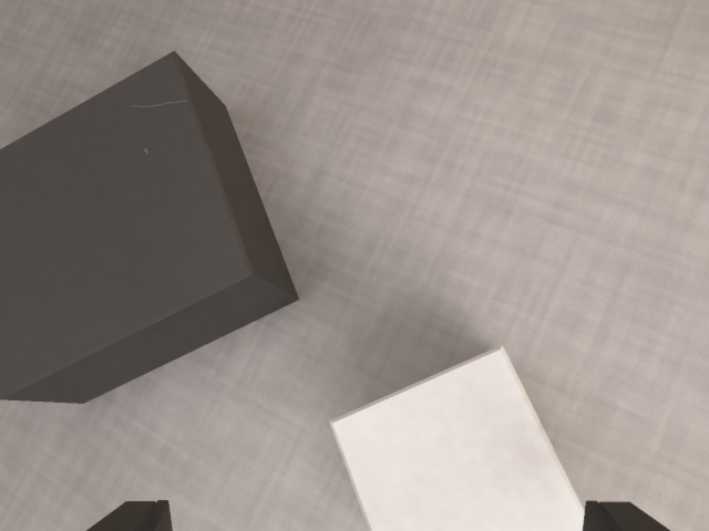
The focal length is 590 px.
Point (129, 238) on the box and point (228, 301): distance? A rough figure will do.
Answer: It's about 0.03 m.
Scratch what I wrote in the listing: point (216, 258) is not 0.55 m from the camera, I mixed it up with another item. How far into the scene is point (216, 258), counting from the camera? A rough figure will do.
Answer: I'd estimate 0.14 m.
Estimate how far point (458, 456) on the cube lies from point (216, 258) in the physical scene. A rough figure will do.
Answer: 0.07 m or so.
